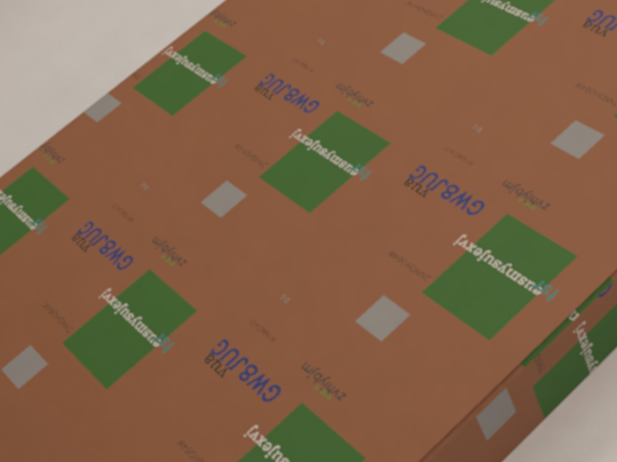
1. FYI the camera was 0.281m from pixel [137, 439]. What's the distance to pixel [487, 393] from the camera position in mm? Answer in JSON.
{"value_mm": 257}
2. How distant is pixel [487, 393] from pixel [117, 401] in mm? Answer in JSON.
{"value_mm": 85}
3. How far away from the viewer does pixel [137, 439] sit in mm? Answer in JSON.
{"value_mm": 281}
